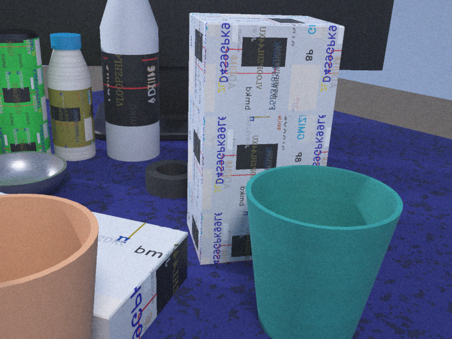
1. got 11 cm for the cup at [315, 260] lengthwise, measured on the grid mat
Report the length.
The overall length of the cup at [315, 260] works out to 11 cm.
